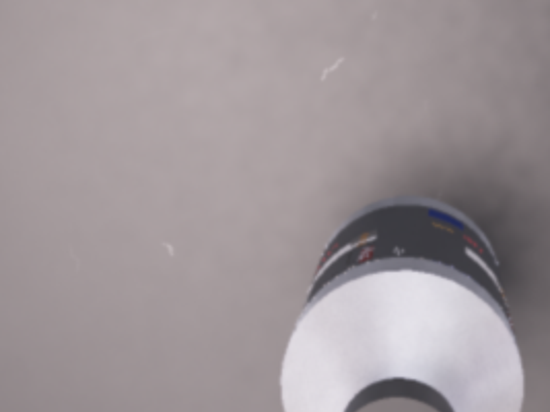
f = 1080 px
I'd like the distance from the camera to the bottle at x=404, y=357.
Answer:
27 cm
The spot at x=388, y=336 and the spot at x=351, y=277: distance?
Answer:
2.6 cm
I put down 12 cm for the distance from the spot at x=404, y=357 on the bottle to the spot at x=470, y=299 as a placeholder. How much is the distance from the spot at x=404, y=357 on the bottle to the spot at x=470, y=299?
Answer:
2.8 cm
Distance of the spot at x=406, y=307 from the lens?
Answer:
28 cm
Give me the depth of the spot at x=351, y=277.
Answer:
29.6 cm
